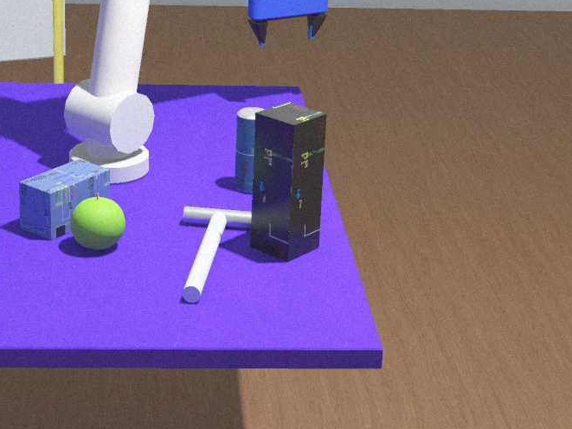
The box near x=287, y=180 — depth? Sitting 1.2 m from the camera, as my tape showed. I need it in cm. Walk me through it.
Distance = 120.0 cm (from the question)
There's nothing to calculate: the depth is 120.0 cm.
